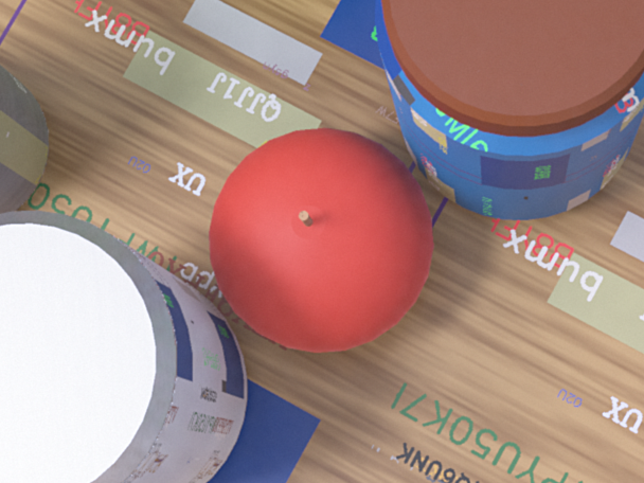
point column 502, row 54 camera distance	34.6 centimeters.
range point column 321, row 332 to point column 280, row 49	10.5 centimeters.
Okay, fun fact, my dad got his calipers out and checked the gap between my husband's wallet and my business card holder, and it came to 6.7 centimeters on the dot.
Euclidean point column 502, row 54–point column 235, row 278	10.7 centimeters.
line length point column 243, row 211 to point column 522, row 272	9.4 centimeters.
